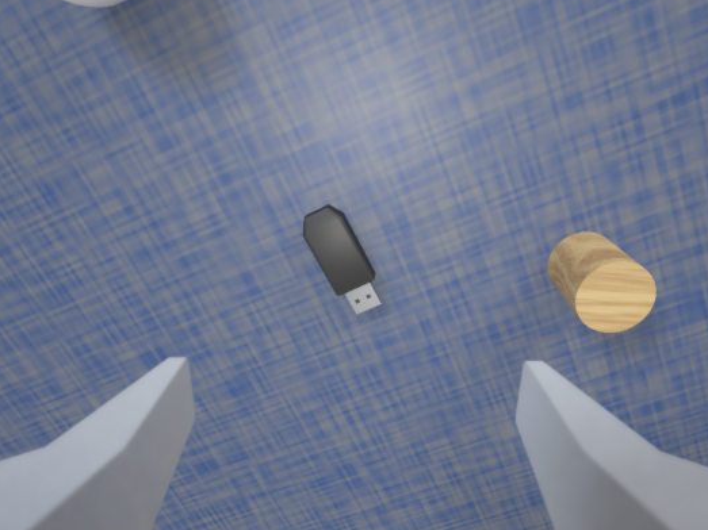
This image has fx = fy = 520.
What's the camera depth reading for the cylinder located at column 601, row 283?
18.4 cm
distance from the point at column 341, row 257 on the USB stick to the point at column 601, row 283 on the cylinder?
9.8 cm
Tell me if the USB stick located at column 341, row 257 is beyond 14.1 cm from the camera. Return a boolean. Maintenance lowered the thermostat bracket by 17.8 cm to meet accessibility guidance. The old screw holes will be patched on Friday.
true
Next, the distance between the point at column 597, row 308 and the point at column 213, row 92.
16.5 cm
